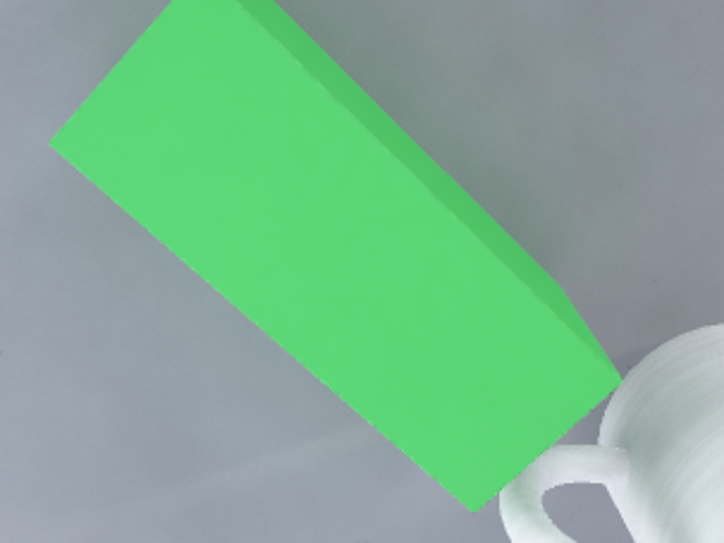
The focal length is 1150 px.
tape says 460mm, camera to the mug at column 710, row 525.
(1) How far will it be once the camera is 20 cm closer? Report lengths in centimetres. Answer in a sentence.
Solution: That comes to 26 cm.
